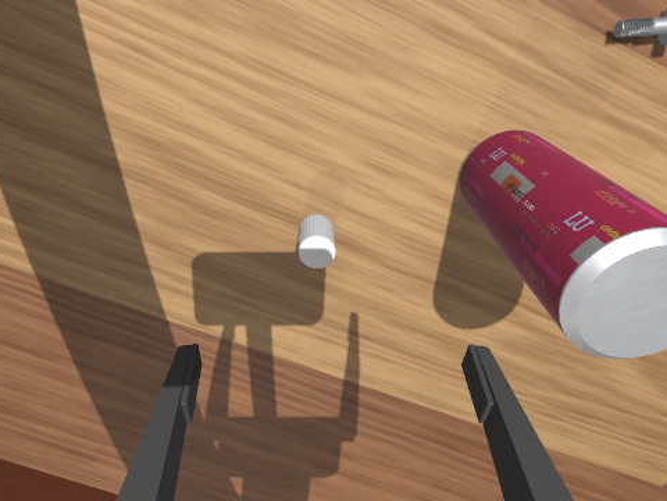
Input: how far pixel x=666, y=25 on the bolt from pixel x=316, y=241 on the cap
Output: 8 in
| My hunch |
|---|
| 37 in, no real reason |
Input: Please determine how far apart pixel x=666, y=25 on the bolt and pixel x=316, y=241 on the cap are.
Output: 8 in
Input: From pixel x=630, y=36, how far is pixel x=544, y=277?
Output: 6 in
